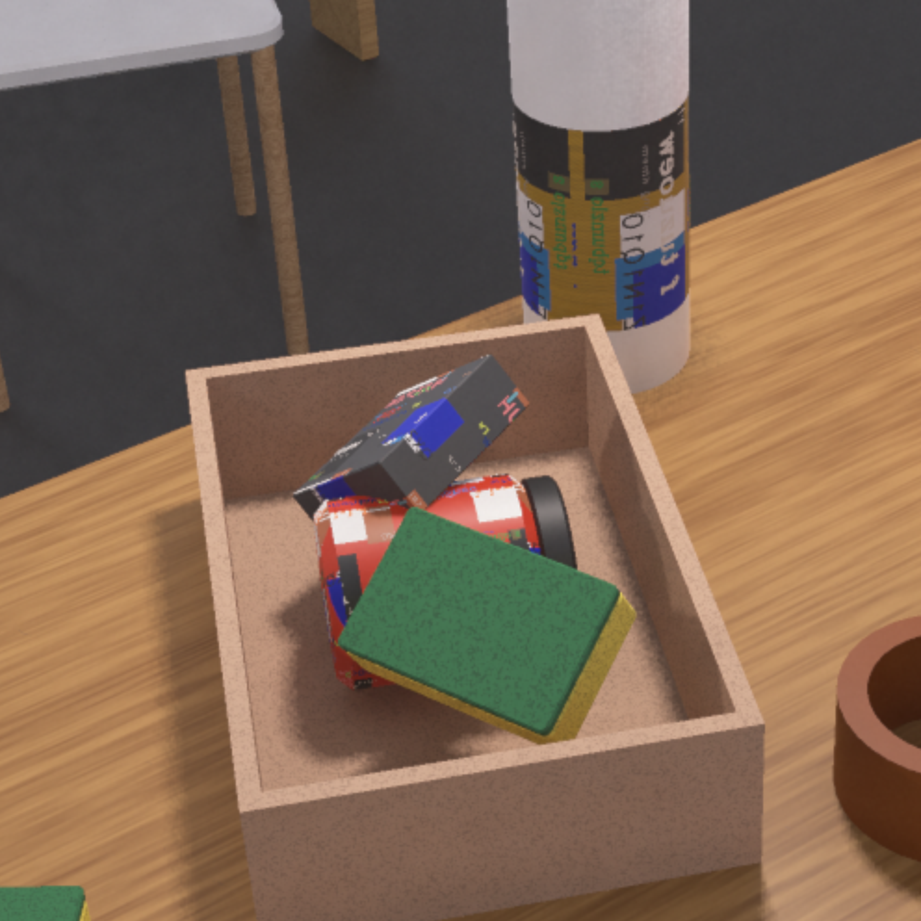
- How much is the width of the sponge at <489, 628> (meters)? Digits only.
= 0.068
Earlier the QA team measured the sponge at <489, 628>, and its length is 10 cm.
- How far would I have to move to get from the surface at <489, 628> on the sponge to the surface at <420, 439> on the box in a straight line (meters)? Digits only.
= 0.105
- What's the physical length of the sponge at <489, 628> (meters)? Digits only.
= 0.1
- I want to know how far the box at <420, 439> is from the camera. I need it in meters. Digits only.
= 0.929
